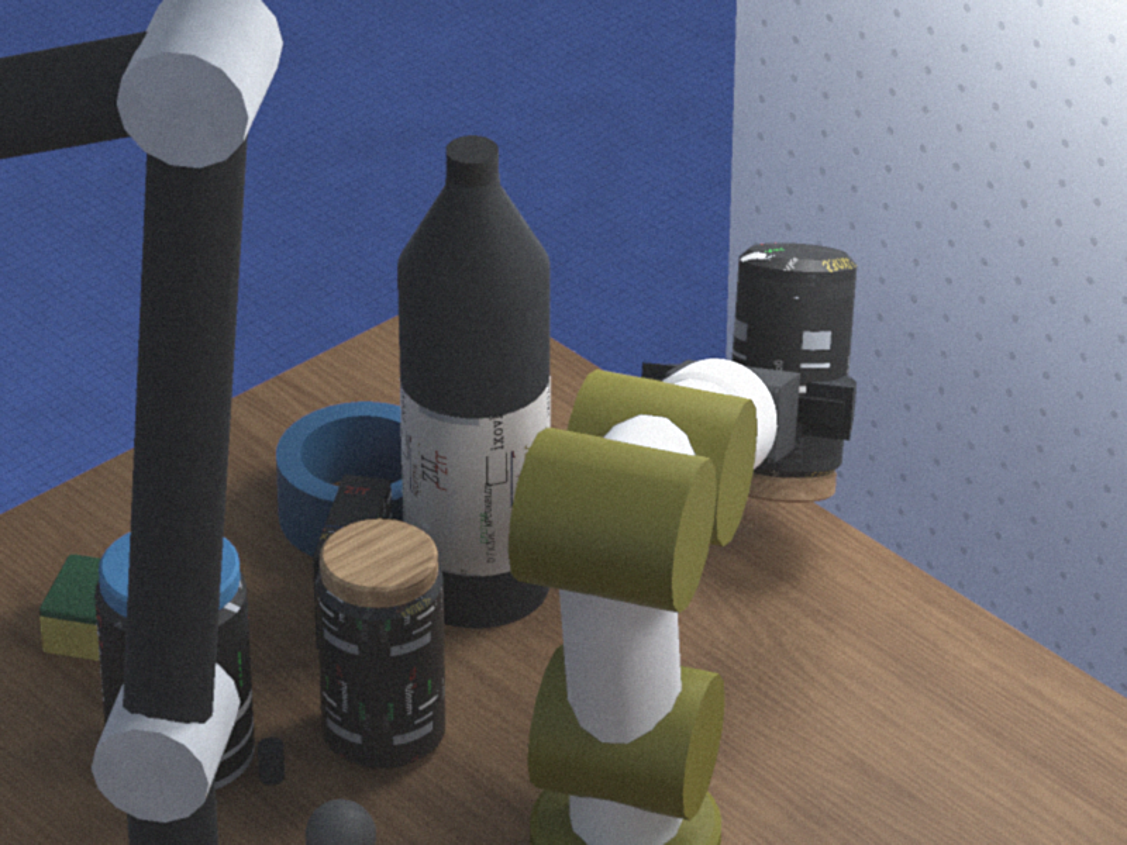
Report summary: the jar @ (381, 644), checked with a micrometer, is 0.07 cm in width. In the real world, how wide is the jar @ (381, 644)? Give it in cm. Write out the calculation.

0.07 cm can't be right, so I'll go by the picture.
Distance ≈ 240.6 cm
Edges: (318, 645), (442, 642)
Size in pixels = √((442 − 318)² + (645 − 642)²) = 124 px
Focal length ≈ 4260 px
Actual size = distance × size in pixels / focal length = 240.6 × 124 / 4260 = 7.0 cm
